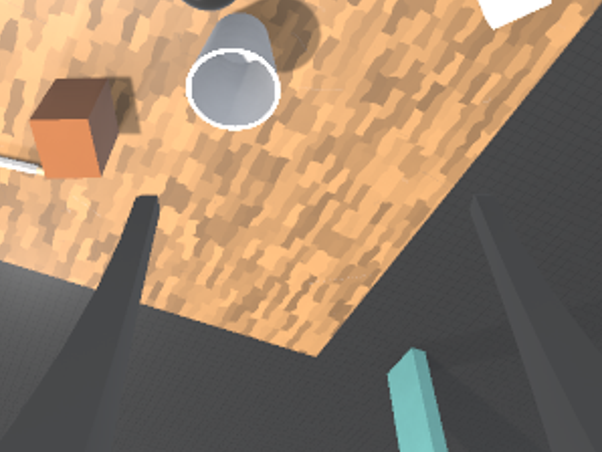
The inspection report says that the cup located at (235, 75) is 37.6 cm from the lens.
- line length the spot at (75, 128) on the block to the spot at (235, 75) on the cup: 10.2 cm
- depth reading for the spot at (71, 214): 47.4 cm
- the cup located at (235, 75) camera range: 37.6 cm
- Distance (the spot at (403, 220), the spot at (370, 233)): 2.7 cm
